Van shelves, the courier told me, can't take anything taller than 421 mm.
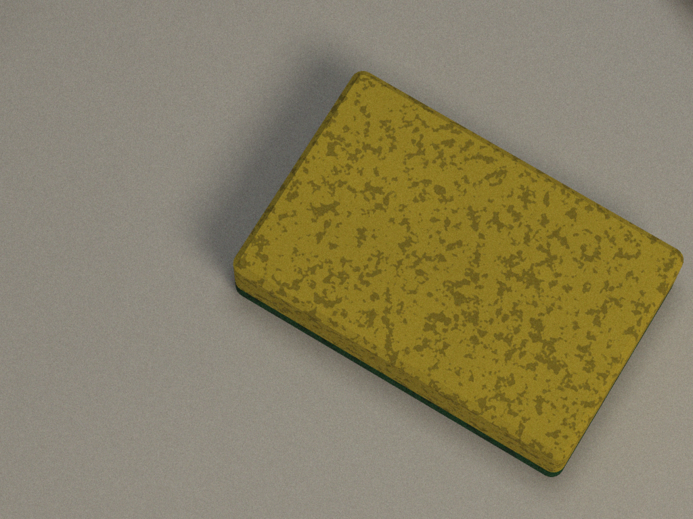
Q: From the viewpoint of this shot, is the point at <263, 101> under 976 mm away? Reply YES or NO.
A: YES.
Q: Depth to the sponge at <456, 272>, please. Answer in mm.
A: 770 mm.
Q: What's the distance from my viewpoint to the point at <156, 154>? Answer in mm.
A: 809 mm.
